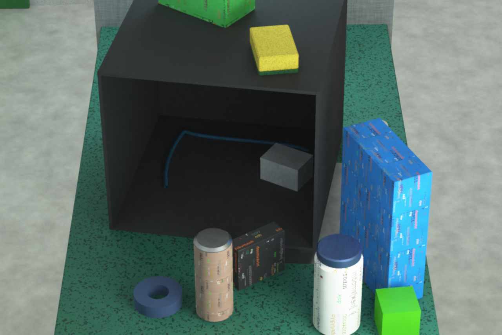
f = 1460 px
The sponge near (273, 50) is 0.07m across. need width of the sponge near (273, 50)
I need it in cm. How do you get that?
Real size ≈ 7.0 cm (given)
There's nothing to calculate: the width is 7.0 cm.
